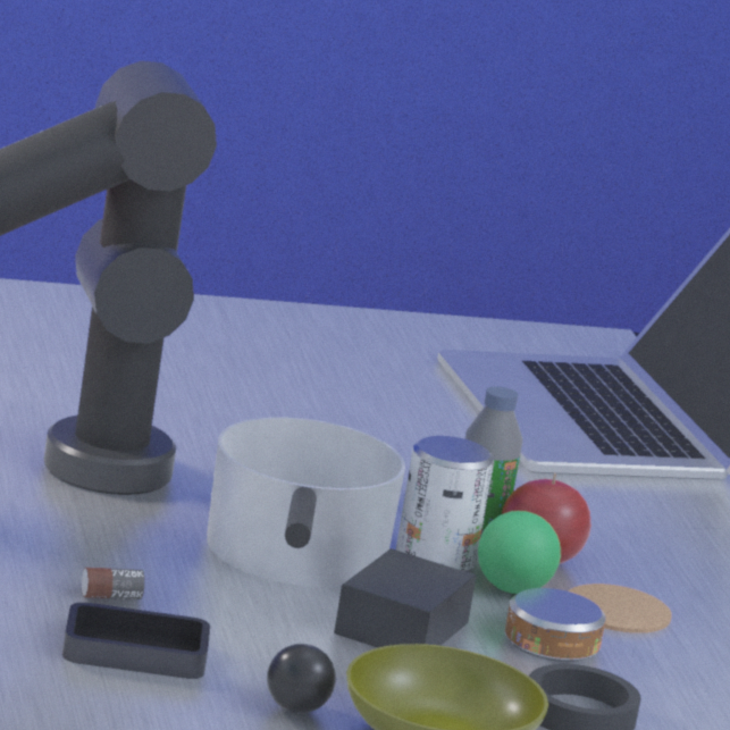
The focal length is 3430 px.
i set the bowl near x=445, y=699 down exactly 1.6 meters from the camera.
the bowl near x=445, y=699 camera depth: 1.6 meters
